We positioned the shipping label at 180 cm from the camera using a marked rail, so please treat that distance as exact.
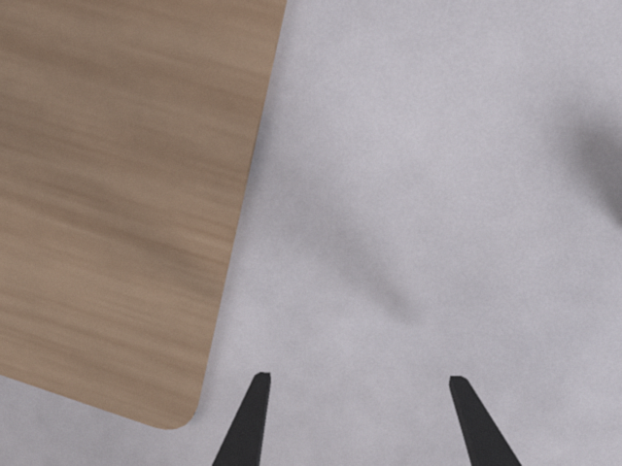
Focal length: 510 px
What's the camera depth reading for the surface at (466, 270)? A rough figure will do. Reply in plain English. The distance from the camera to the surface at (466, 270) is 15 cm.
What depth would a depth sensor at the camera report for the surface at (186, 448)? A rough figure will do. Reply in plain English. The surface at (186, 448) is at a depth of 19 cm.
